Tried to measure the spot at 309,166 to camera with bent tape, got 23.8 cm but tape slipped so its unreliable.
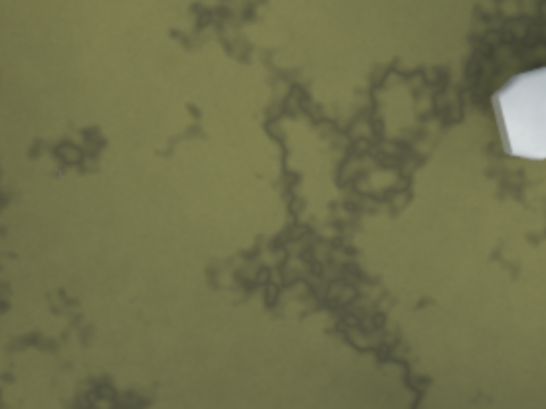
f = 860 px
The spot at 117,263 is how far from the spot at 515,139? 9.5 cm
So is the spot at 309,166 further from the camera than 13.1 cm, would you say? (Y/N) Y
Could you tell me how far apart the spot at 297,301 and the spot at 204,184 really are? 3.4 cm
